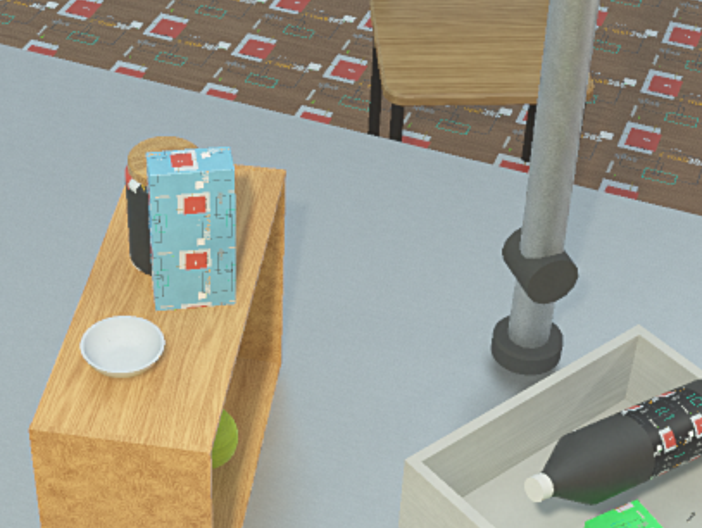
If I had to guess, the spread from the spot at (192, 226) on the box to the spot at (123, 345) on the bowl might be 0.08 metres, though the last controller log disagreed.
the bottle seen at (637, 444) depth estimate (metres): 1.87
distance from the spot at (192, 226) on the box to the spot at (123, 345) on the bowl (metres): 0.15
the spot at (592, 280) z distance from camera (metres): 2.34
